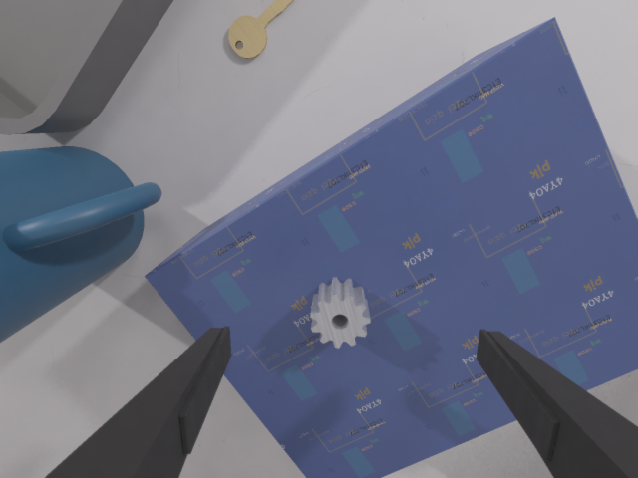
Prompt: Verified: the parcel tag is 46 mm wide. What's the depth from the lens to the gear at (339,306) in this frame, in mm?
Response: 132 mm.

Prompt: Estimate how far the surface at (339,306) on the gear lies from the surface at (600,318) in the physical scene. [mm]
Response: 103 mm.

